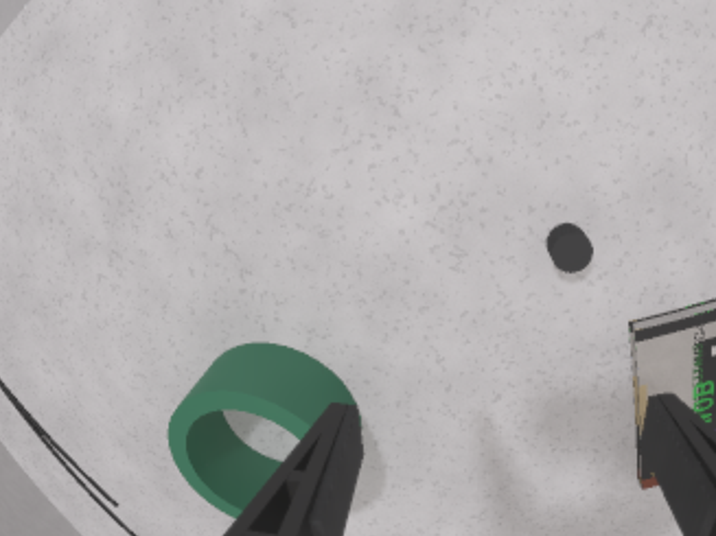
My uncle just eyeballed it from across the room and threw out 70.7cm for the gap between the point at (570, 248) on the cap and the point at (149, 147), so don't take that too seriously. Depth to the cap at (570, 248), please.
21cm

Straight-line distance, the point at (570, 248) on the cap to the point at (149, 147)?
21.3cm

